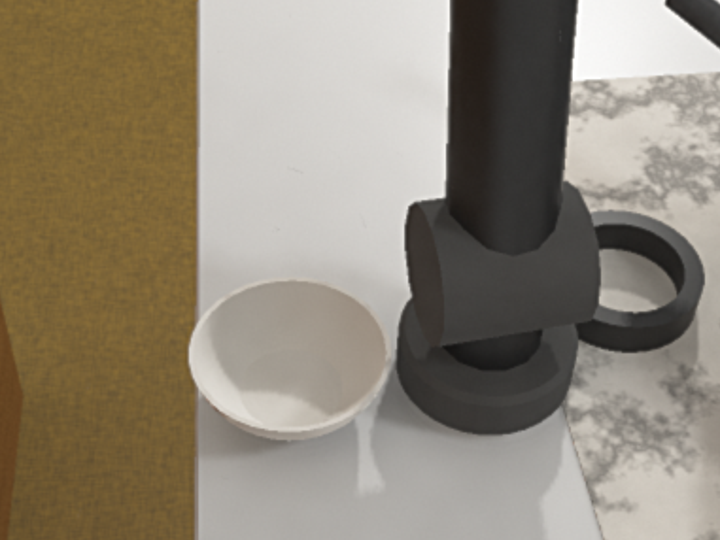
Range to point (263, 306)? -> 81.6 centimetres or so.
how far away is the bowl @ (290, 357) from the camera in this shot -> 81.7 centimetres, roughly.
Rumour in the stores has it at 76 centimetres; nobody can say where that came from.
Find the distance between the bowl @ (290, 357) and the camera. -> Depth: 81.7 centimetres.
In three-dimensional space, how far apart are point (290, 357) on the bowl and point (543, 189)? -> Roughly 20.3 centimetres.
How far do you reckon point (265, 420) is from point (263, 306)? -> It's about 7.1 centimetres.
